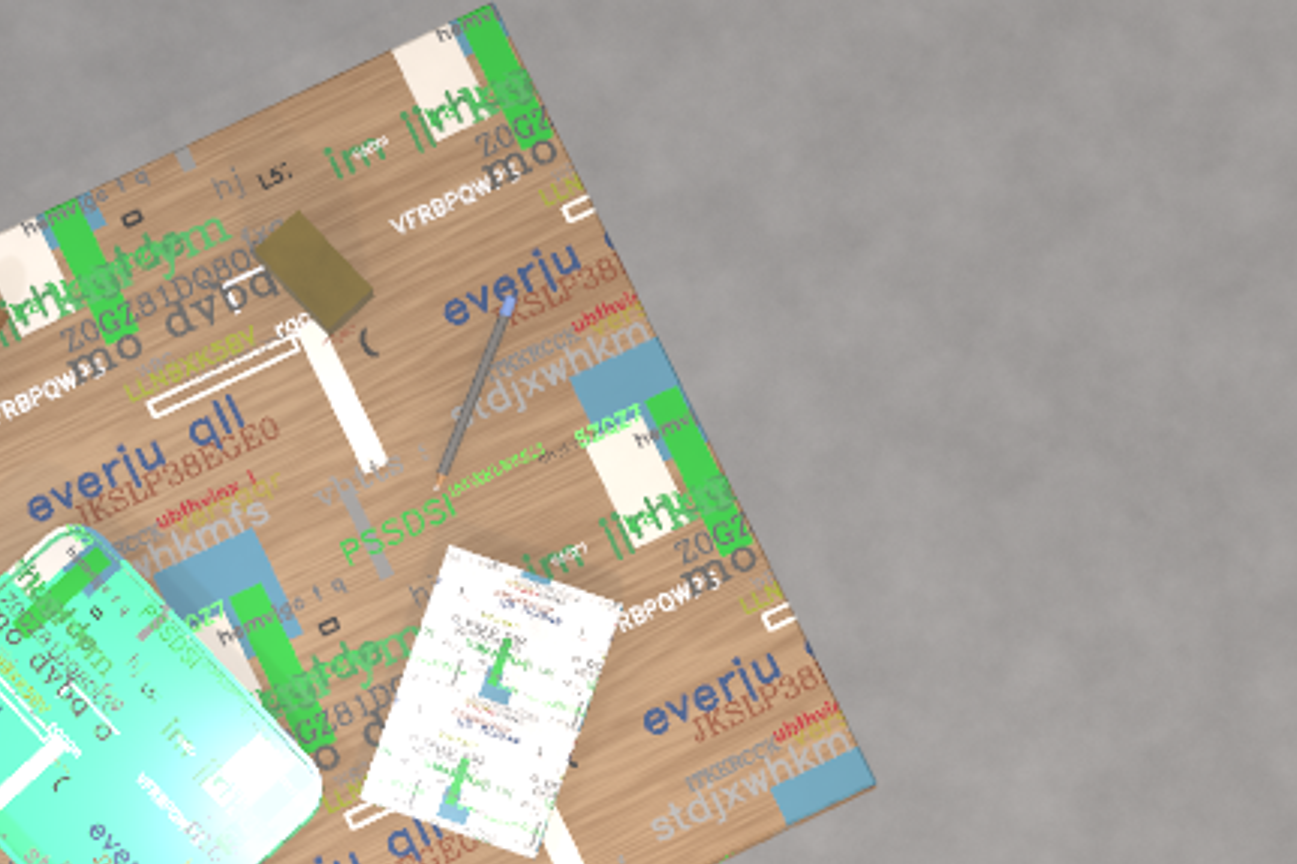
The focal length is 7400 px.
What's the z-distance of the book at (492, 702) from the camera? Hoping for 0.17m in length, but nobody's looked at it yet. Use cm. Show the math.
Physical span ≈ 17.4 cm
Edge pixels: (448, 826), (535, 576)
Span in the image = sqrt((535 - 448)^2 + (826 - 576)^2) = 265 px
Depth = focal length * physical span / span in the image = 7400 * 17.4 / 265 = 485.9 cm
